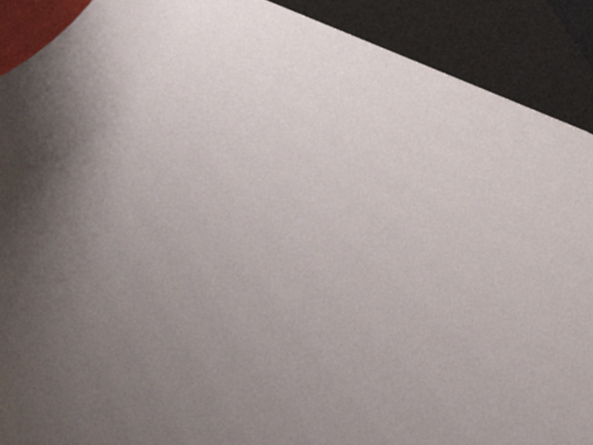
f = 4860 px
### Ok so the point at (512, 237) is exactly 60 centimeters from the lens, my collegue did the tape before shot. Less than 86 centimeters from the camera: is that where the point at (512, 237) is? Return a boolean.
true

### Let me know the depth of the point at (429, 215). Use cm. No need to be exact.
The camera is 59 centimeters from the point at (429, 215).

